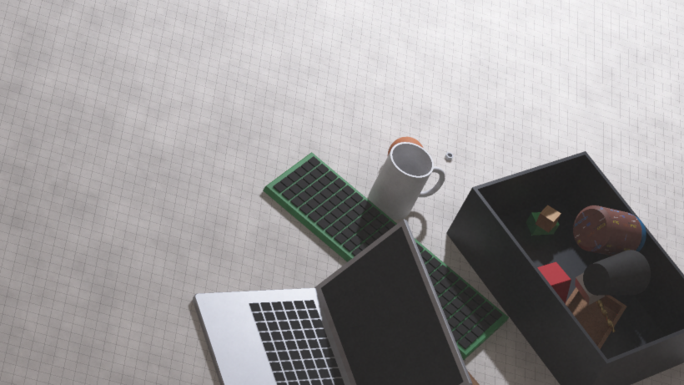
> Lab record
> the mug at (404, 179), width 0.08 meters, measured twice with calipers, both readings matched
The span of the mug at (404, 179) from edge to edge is 0.08 meters.
